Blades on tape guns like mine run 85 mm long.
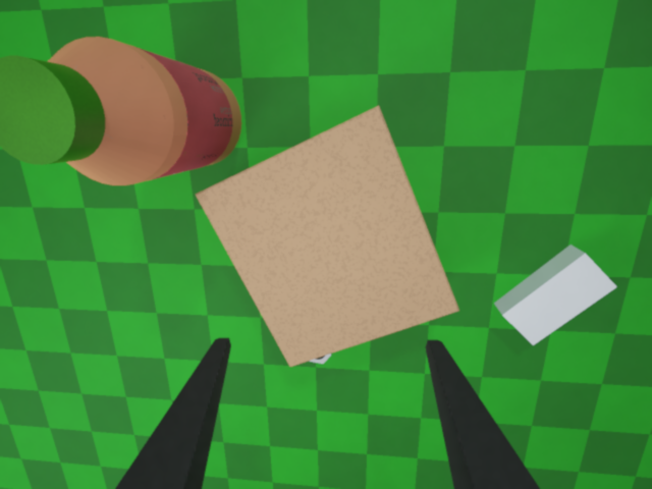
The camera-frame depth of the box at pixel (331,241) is 184 mm.
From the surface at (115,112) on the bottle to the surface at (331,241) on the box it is 105 mm.
